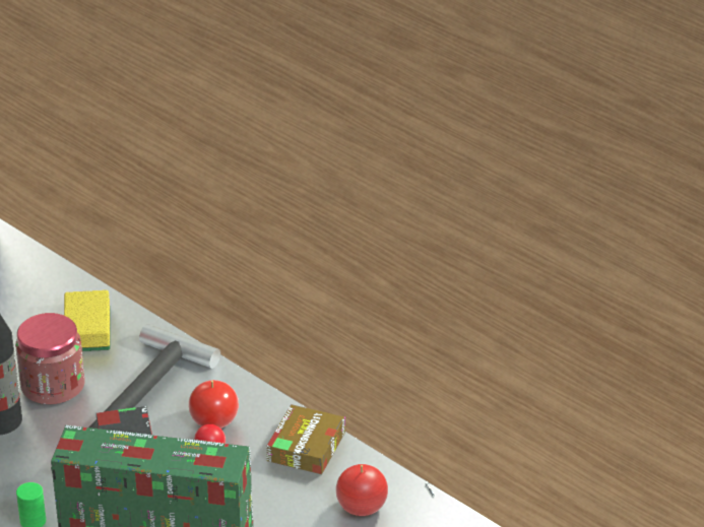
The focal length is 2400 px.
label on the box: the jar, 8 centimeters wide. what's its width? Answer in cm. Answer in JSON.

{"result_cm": 8}

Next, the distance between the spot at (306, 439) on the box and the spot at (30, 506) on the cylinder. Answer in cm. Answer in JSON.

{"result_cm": 35}

